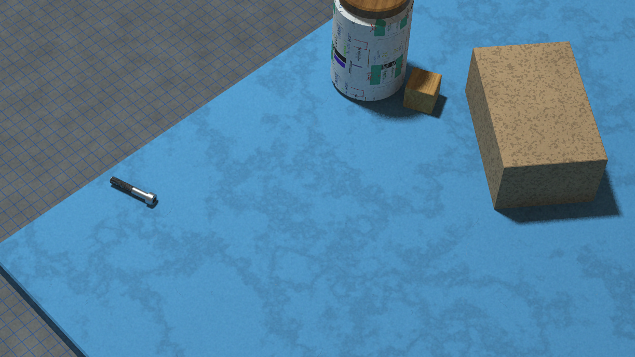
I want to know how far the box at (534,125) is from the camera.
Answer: ~1204 millimetres
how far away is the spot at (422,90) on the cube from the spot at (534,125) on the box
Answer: ~139 millimetres
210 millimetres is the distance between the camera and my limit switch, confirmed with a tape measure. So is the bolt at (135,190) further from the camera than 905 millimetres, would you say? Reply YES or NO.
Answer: YES
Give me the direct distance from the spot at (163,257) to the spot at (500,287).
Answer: ~336 millimetres
